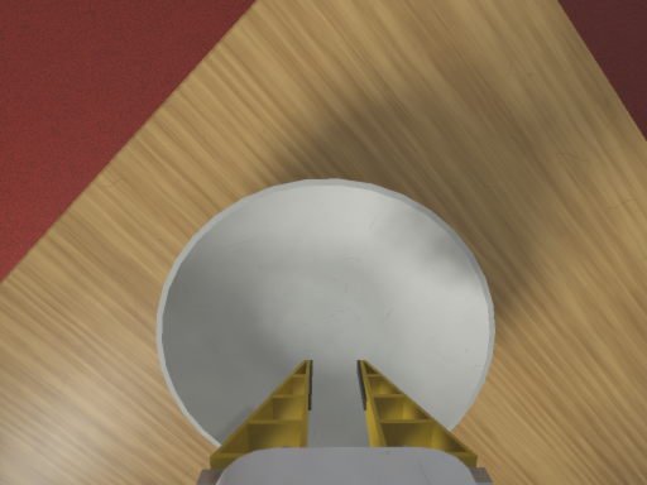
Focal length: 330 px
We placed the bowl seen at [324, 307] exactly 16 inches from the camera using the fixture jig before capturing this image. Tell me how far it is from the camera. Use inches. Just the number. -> 16
